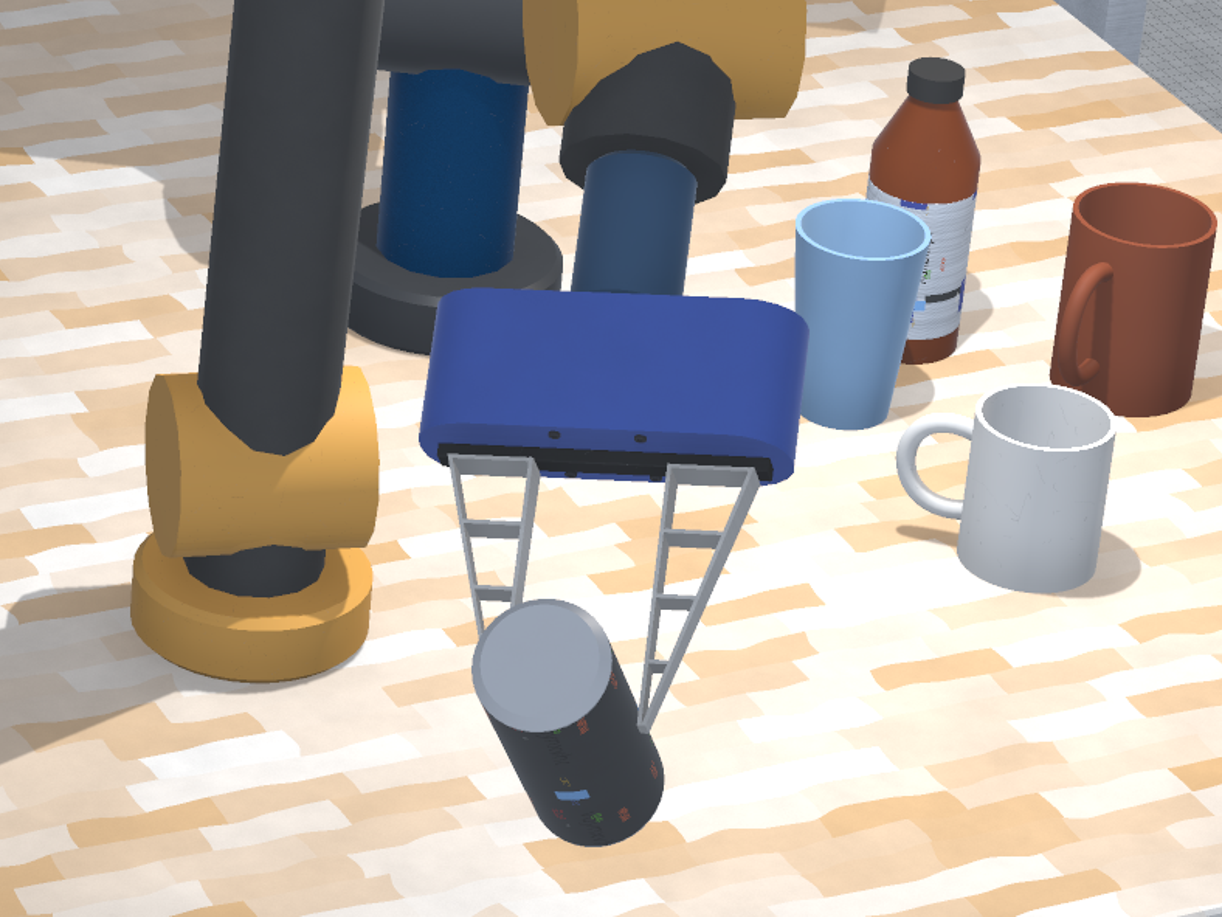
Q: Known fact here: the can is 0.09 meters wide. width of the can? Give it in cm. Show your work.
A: Physical span = 9.0 cm (given)
So the width is 9.0 cm.
